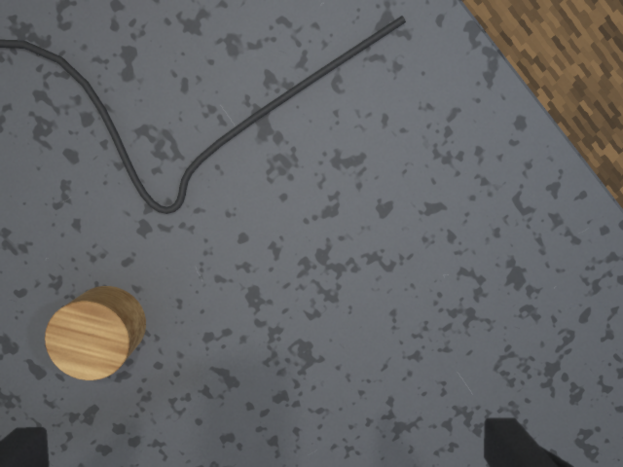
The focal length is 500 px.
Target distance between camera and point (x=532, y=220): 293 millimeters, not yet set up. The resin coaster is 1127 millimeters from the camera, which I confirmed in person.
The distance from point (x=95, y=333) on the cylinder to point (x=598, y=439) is 237 millimeters.
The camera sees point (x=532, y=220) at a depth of 225 millimeters.
